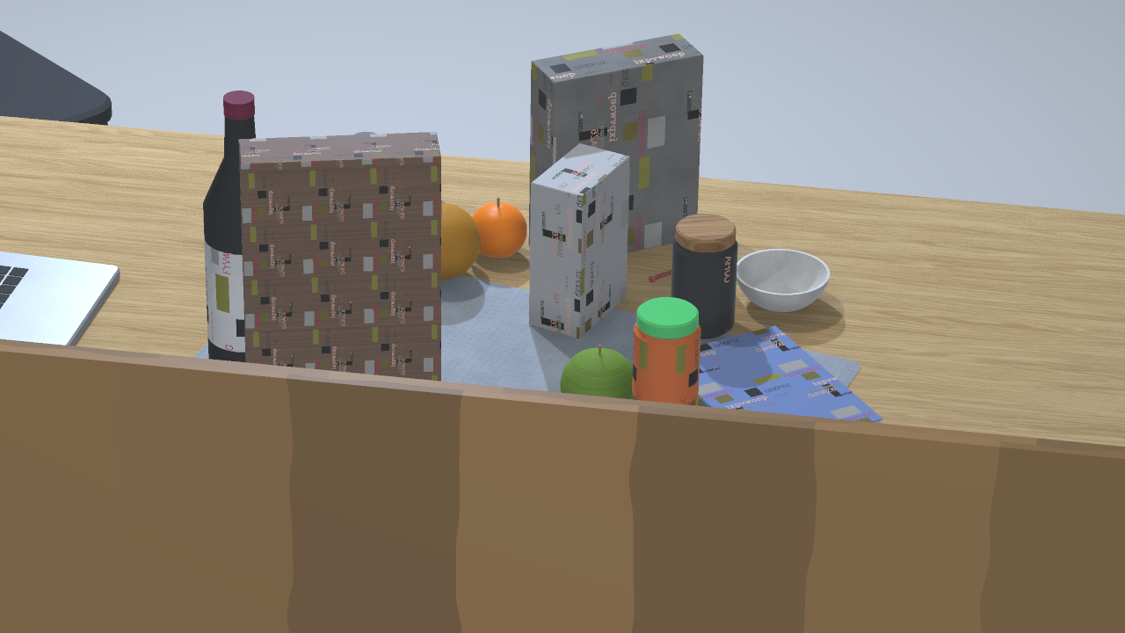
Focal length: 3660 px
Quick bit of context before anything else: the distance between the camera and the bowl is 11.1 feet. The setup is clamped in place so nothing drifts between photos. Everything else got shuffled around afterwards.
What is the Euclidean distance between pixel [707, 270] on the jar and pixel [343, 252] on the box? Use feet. About 1.2 feet
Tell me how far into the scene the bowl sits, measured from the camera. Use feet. 11.1 feet
